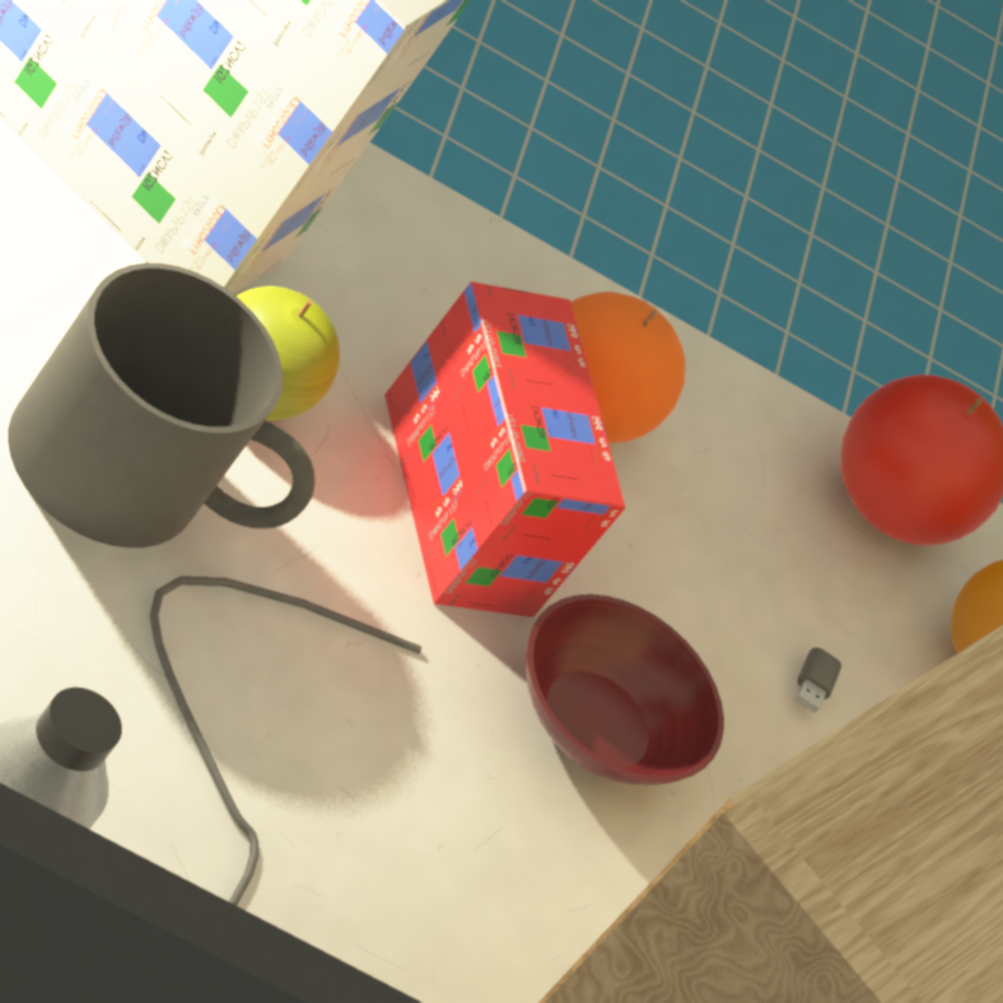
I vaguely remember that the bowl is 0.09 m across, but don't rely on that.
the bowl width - 0.1 m
